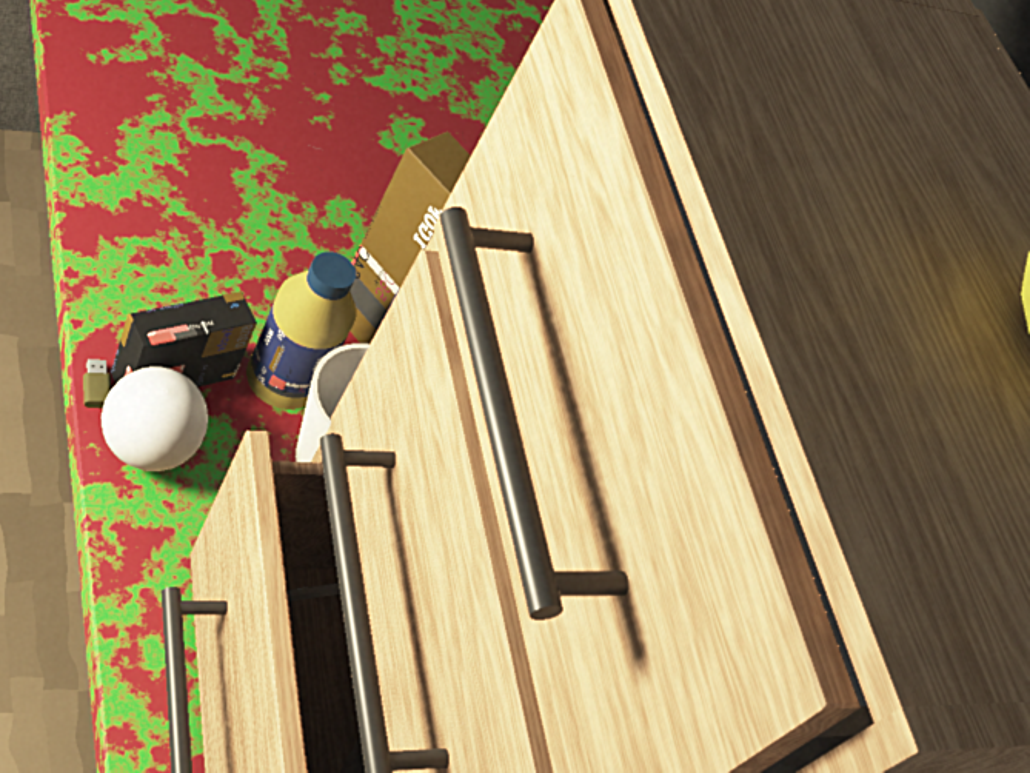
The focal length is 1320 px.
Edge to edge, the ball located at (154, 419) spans 6.5 centimeters.
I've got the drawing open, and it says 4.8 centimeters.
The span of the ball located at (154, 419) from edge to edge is 4.8 centimeters.
